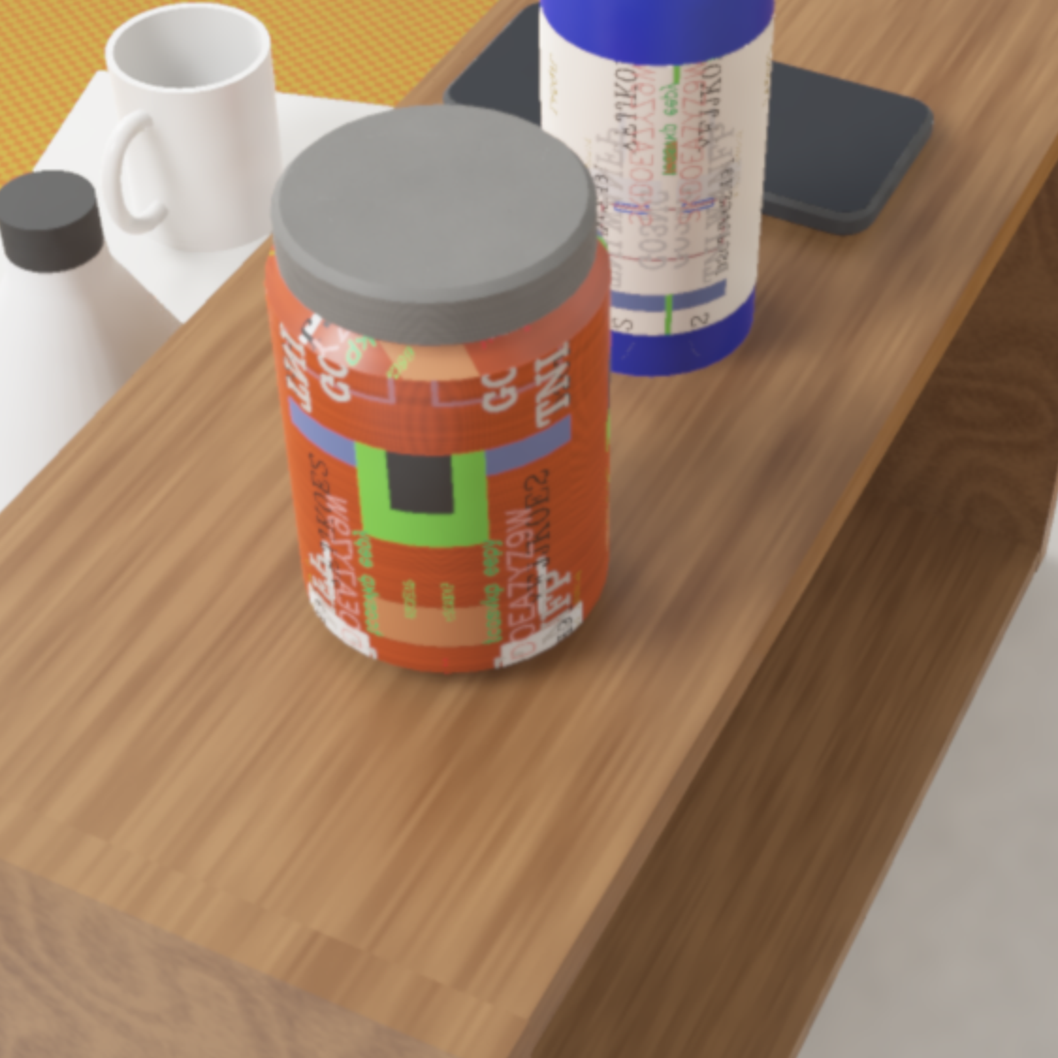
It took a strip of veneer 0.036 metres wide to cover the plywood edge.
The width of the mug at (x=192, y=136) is 0.085 metres.
